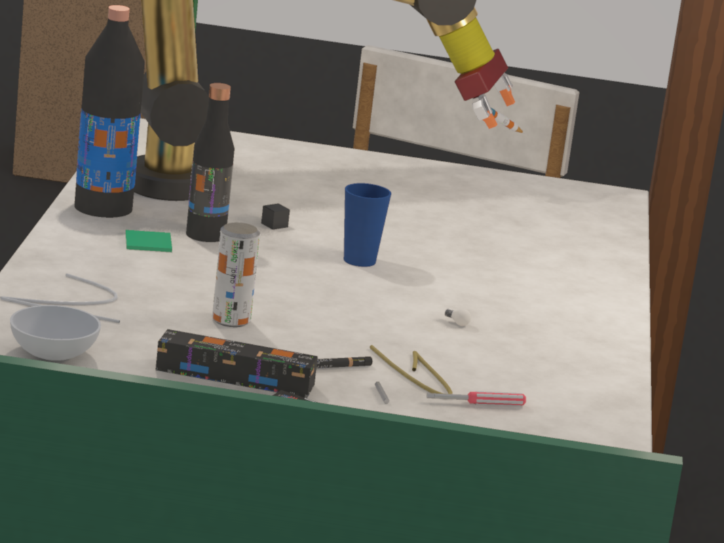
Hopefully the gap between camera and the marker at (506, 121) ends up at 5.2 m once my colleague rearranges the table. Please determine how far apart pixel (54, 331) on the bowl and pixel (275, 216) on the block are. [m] ~0.58 m.
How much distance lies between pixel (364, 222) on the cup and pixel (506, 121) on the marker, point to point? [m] ~0.48 m.
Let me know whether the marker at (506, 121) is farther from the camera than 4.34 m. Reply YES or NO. NO.
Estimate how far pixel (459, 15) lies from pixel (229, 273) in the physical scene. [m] ~0.78 m.
